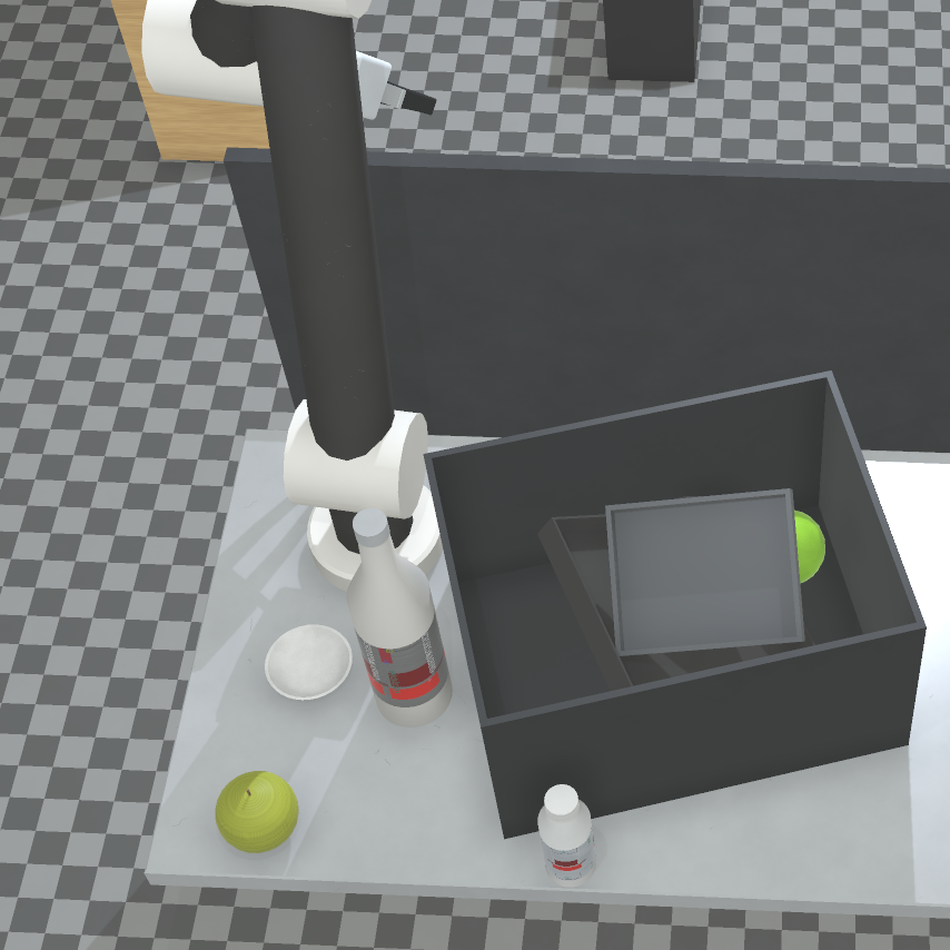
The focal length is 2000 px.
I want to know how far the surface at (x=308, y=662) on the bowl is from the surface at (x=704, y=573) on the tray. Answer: About 44 cm, straight-line.
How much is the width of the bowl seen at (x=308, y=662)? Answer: That'd be about 8 cm.
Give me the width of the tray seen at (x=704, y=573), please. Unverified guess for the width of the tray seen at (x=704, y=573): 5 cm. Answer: About 17 cm across.
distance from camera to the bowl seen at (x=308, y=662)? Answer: Estimated at 200 cm.
